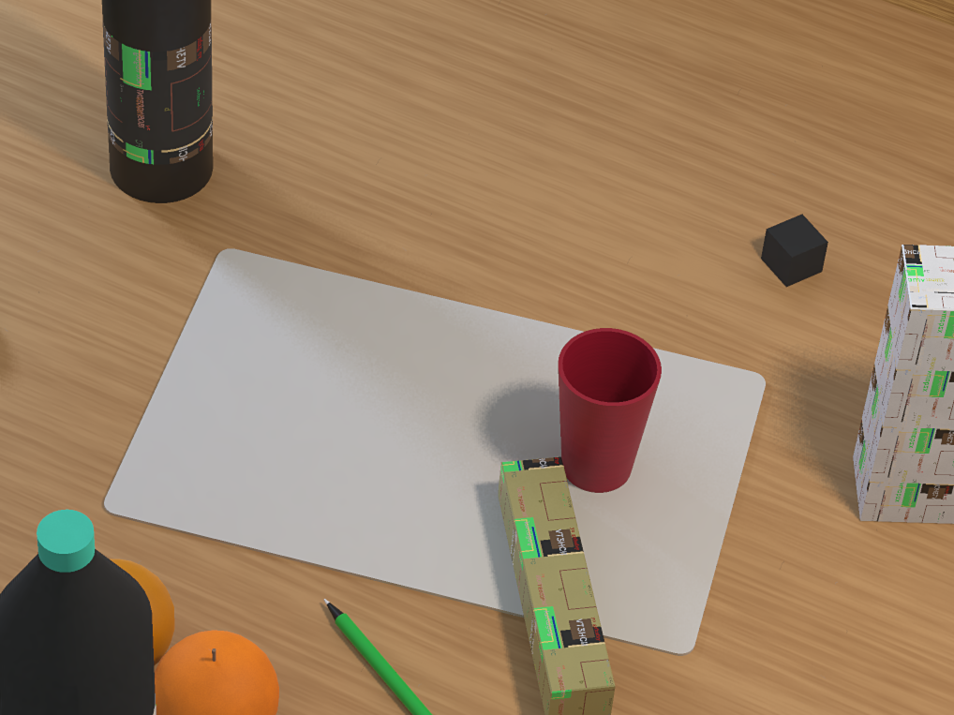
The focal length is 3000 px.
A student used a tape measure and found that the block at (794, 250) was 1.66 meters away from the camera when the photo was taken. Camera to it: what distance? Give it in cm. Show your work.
Distance = 166.0 cm (your figure)
There's nothing to calculate: the depth is 166.0 cm.
